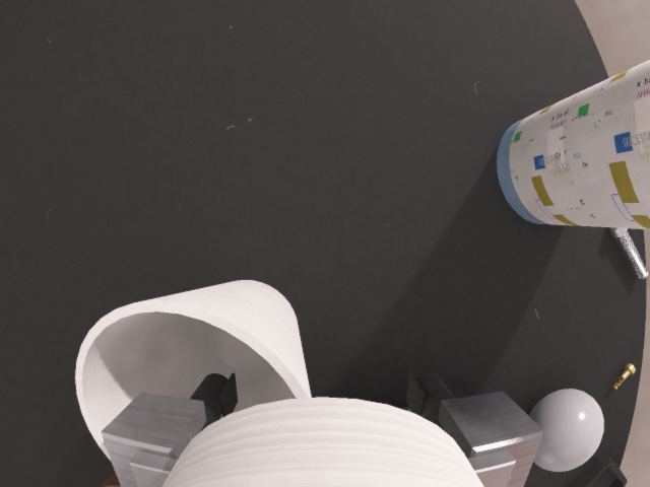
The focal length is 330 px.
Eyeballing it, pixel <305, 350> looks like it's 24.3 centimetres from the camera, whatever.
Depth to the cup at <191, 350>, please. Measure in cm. 16.2 centimetres
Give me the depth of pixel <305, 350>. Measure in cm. 18.5 centimetres
